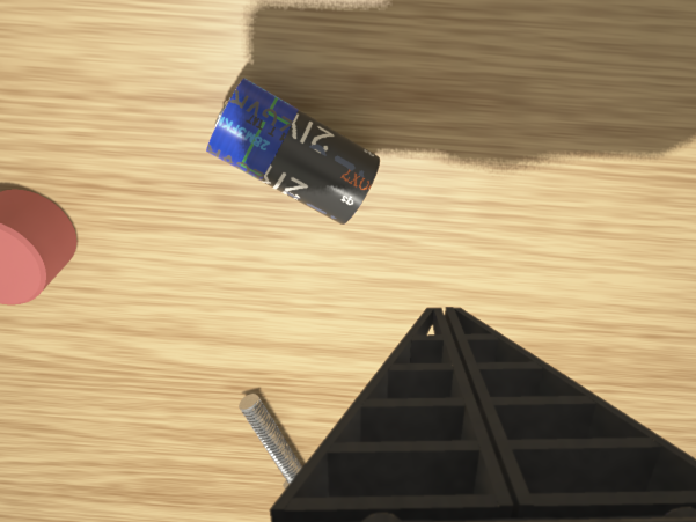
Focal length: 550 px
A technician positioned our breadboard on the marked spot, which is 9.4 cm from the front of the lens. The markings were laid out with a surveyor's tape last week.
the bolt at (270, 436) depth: 25.4 cm
